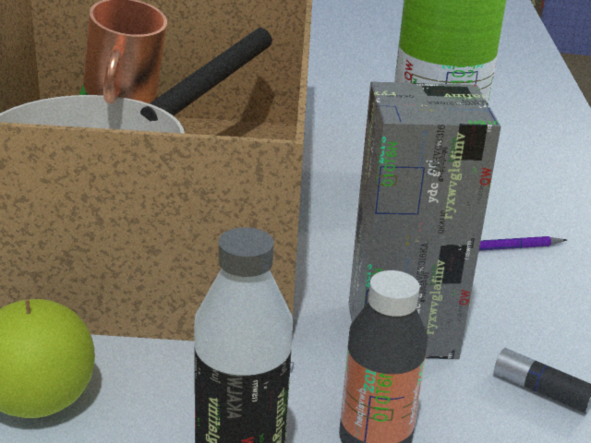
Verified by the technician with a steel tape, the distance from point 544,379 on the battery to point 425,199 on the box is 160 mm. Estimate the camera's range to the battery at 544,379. 675 mm
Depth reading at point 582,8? 3684 mm
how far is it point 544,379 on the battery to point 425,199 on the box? 160 mm
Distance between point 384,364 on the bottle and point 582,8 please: 3411 mm
